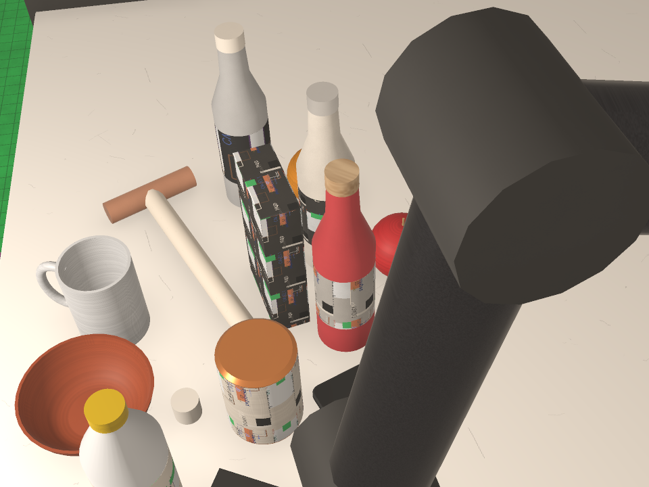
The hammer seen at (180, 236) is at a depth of 97.4 cm.
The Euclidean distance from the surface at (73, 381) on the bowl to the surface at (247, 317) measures 18.5 cm.
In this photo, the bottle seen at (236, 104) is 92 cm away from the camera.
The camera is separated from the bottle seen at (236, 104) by 92 cm.
